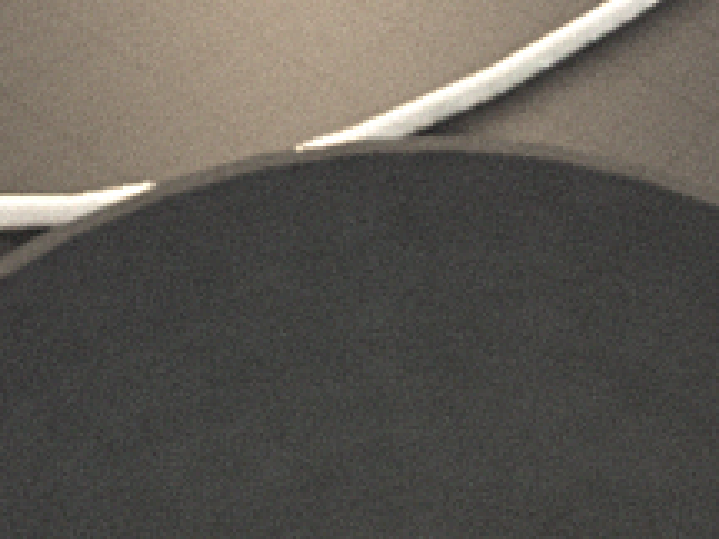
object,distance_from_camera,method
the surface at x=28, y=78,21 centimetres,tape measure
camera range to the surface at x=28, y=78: 21 centimetres
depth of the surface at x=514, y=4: 22 centimetres
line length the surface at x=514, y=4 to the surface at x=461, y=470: 11 centimetres
